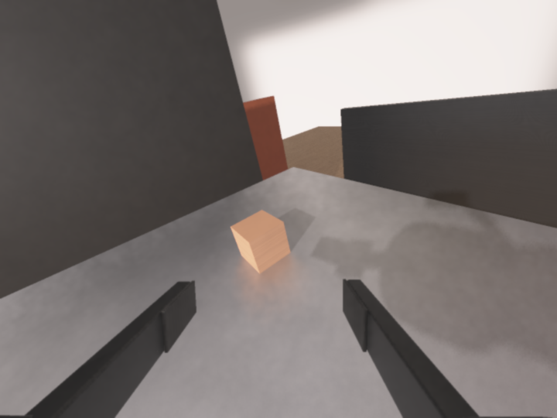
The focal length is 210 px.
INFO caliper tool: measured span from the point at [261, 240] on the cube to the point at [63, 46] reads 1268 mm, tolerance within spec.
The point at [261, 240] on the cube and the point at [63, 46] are 1268 mm apart.
